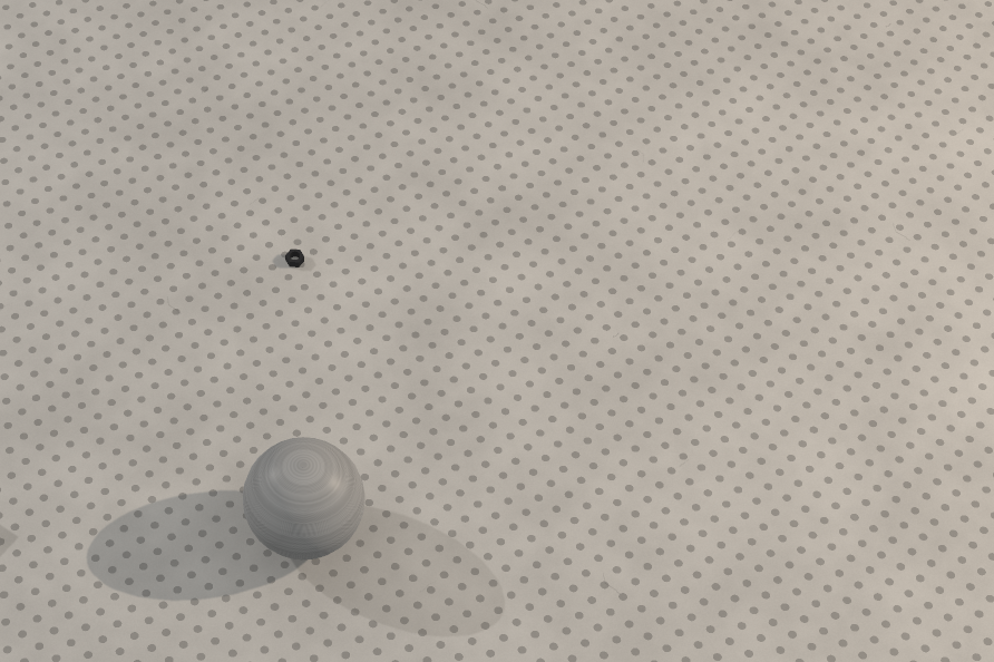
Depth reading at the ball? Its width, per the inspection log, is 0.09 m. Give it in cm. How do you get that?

Real size = 9.0 cm (given)
Opposite edges: (250, 471), (358, 525)
Size in the image = √((358 − 250)² + (525 − 471)²) = 121 px
Focal length ≈ 2610 px
Depth = focal length × real size / size in the image = 2610 × 9.0 / 121 = 194.1 cm
